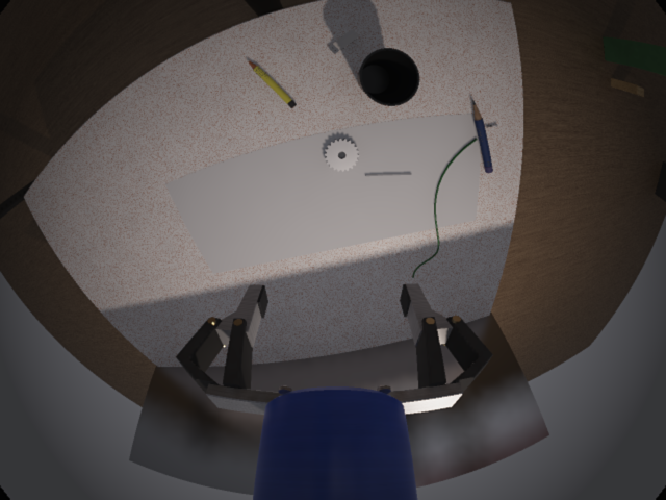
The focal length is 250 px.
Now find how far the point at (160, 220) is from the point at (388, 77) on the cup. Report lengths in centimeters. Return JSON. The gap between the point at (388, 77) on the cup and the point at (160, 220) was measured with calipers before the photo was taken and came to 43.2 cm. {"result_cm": 43.2}
